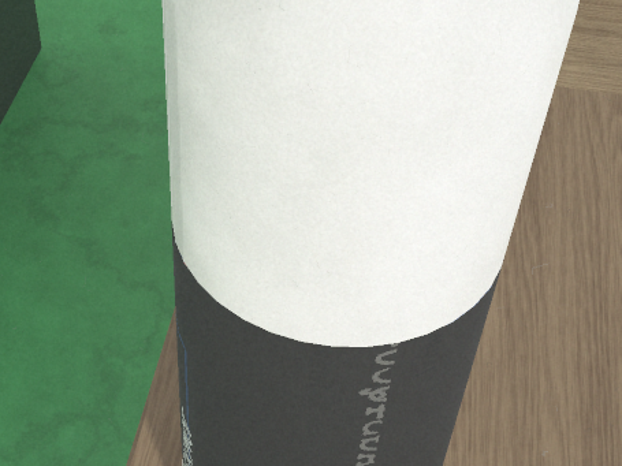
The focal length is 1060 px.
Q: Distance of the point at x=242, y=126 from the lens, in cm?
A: 20.9cm
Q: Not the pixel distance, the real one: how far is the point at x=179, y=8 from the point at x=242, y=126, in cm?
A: 2.6cm
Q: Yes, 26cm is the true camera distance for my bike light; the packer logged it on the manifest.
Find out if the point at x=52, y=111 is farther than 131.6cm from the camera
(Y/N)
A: Y
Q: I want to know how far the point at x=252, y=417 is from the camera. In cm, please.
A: 28.1cm
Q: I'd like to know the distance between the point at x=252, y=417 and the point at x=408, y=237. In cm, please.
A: 8.3cm
